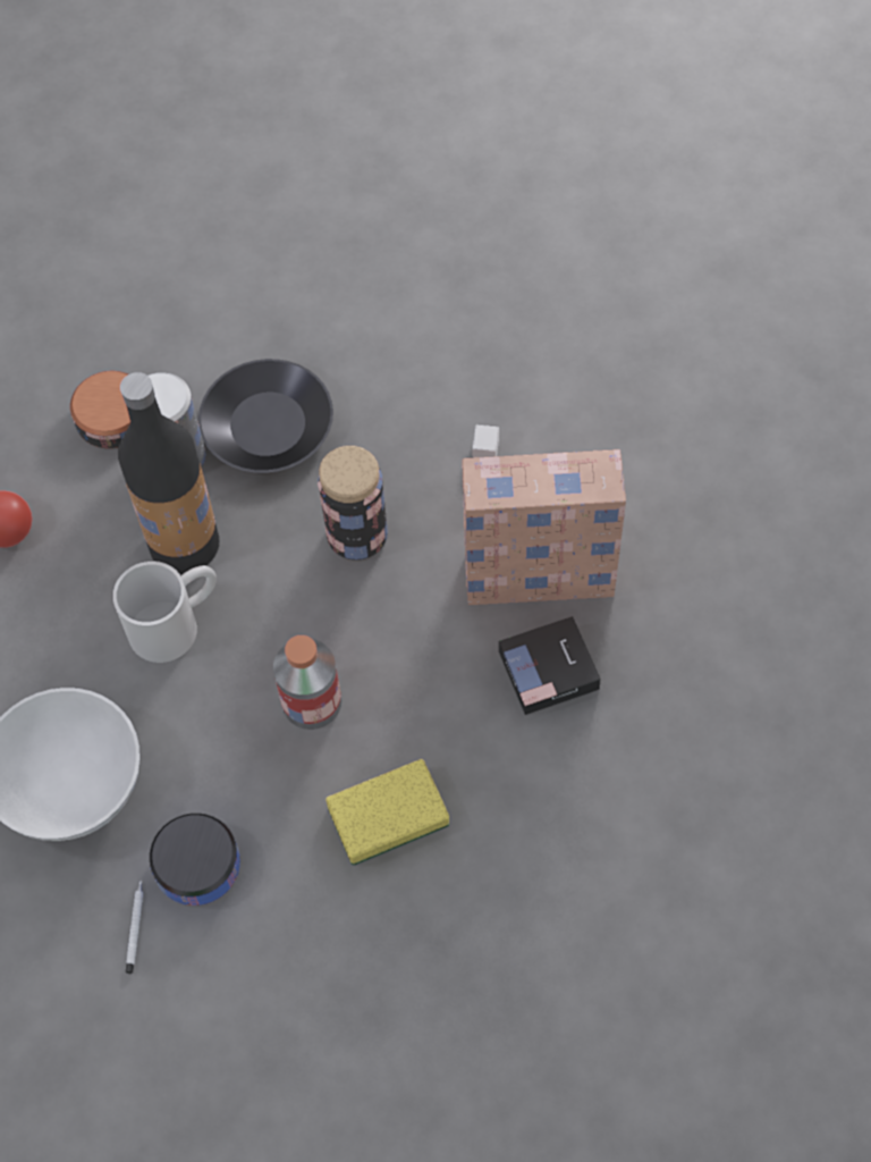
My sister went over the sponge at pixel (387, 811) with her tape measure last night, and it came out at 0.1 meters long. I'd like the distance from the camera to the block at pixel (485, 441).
1.92 meters
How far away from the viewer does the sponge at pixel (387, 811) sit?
1.74 meters
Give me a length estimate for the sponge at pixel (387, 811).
0.1 meters
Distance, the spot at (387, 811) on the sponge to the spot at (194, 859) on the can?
0.18 meters
